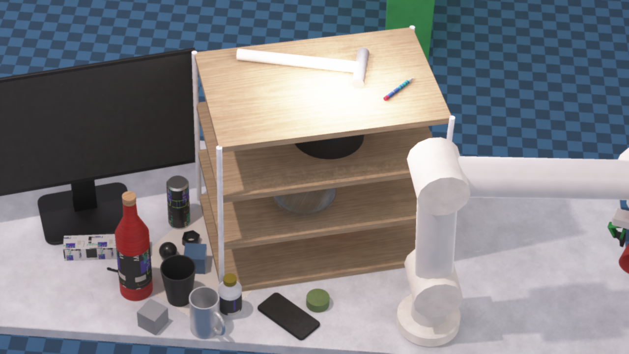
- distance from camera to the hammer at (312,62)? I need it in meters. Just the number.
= 3.17
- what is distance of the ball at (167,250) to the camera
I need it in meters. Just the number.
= 3.36
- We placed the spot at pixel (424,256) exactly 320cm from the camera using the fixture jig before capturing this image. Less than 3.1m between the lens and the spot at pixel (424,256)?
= no
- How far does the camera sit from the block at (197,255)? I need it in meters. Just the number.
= 3.47
